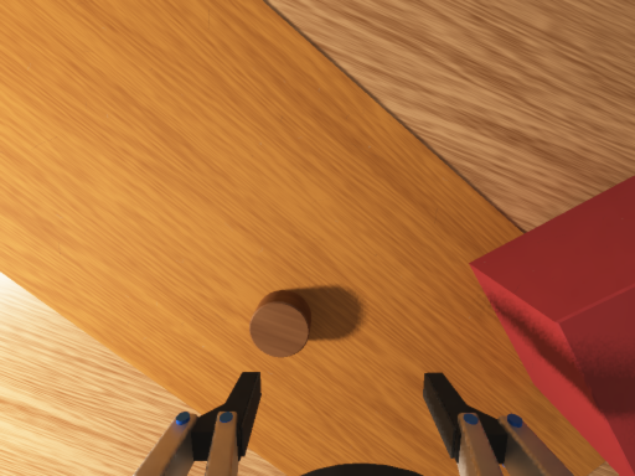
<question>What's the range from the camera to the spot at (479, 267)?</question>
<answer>7.5 inches.</answer>
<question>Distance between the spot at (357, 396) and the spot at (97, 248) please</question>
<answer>8 inches.</answer>
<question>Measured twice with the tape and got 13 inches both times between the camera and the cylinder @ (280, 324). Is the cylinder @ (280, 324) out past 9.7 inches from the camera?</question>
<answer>Yes.</answer>
